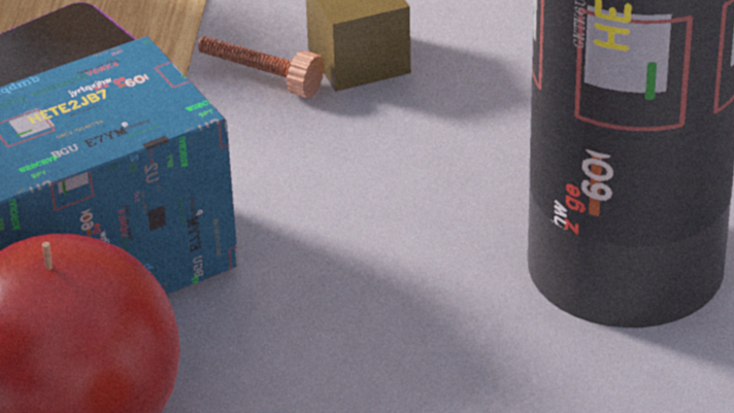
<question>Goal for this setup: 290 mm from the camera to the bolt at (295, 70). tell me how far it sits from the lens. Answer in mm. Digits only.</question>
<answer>980</answer>
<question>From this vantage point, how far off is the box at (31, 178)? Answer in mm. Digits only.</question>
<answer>831</answer>
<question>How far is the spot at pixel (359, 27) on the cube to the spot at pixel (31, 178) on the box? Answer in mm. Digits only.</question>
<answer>200</answer>
